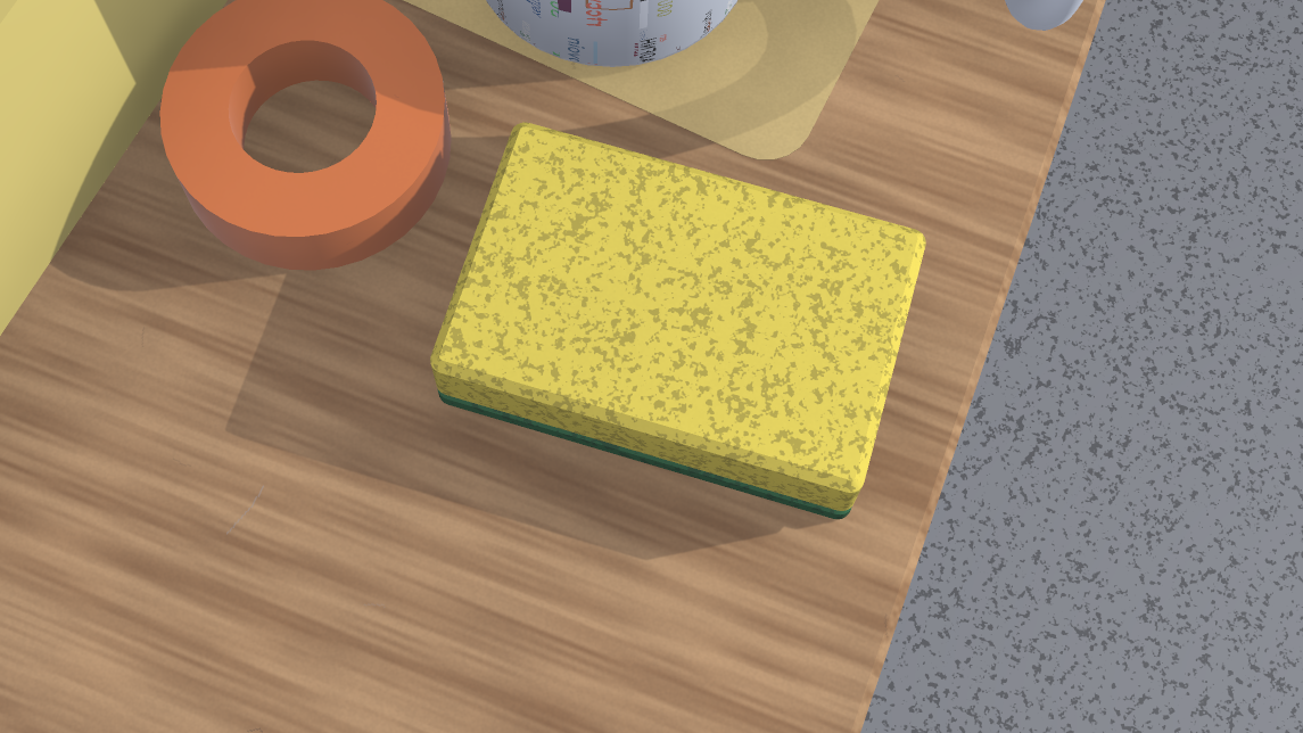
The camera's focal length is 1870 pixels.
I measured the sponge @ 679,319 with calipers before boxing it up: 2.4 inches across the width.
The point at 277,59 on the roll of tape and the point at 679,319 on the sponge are 4.3 inches apart.
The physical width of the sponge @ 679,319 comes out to 2.4 inches.
